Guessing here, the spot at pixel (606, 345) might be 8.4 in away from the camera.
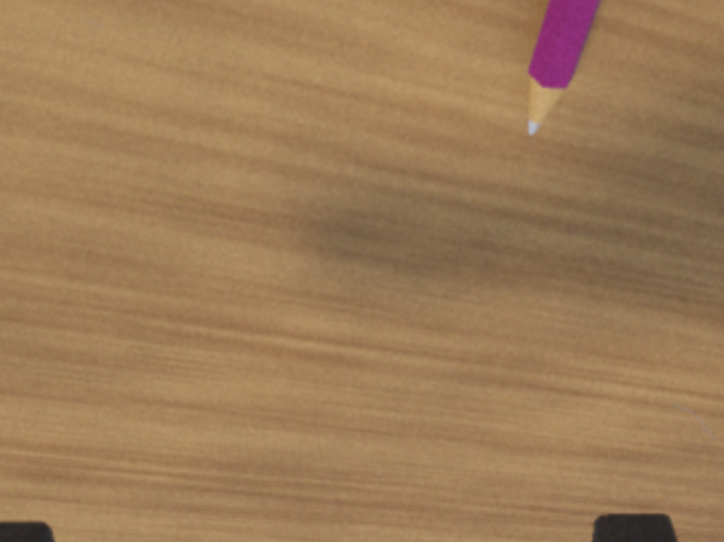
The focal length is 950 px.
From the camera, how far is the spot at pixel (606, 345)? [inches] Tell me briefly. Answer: 8.9 in or so.
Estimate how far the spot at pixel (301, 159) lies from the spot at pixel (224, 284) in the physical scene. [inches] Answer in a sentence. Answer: It comes to 1.6 in.
